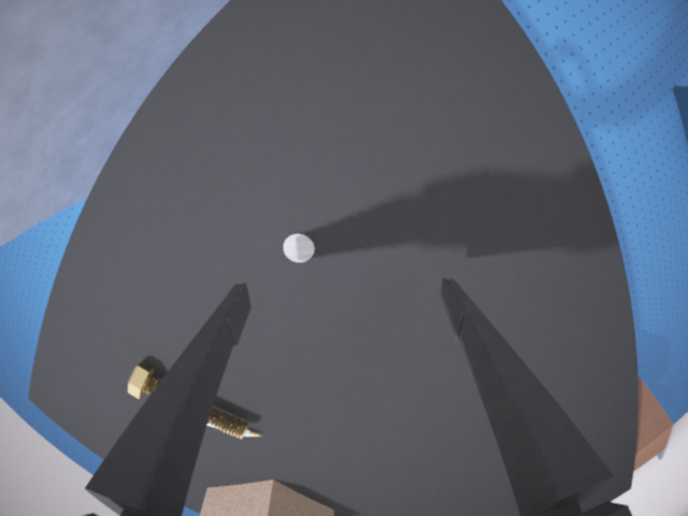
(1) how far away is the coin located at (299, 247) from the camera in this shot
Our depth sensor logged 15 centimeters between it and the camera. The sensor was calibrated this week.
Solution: The answer is 15 centimeters.
